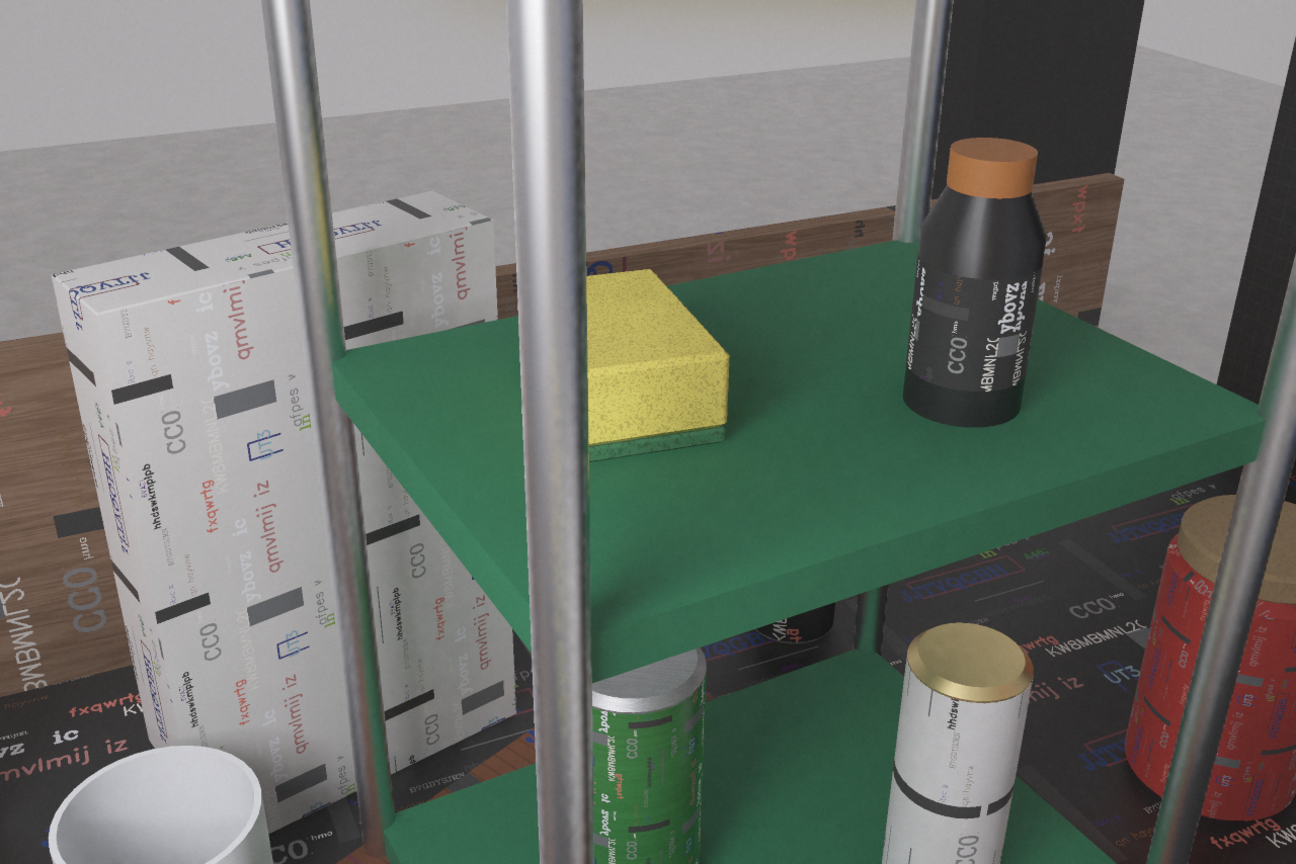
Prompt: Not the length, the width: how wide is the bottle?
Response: 4.4 cm

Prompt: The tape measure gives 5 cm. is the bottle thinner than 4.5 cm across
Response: no

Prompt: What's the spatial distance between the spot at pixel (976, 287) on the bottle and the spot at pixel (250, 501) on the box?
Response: 37.9 cm

